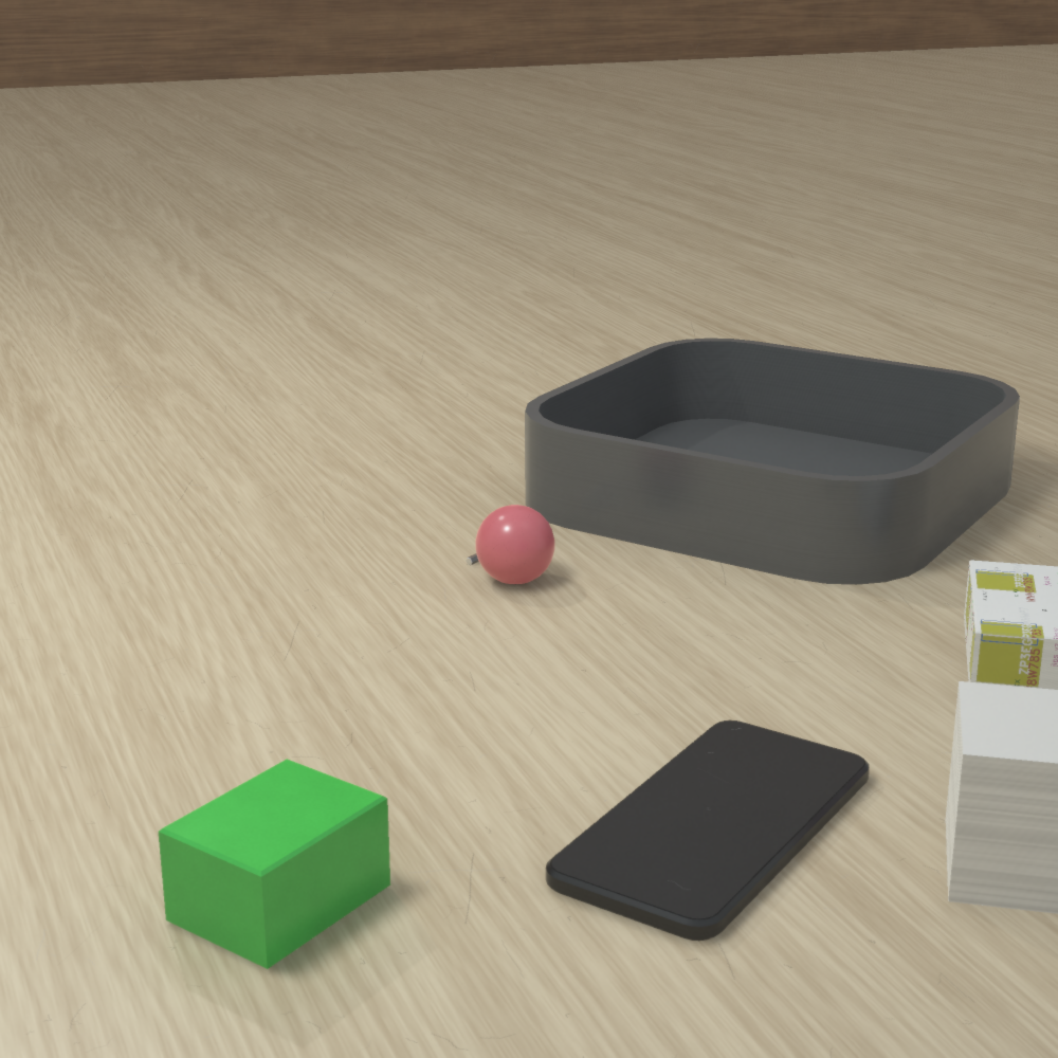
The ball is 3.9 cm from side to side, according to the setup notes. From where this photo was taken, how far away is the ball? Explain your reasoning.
Real span ~ 3.9 cm (as stated)
Opposite edges: (475, 544), (553, 544)
Span in the image = 553 - 475 = 78 px
Focal length ~ 1700 px
Distance from the camera = focal length * real span / span in the image = 1700 * 3.9 / 78 = 85.0 cm
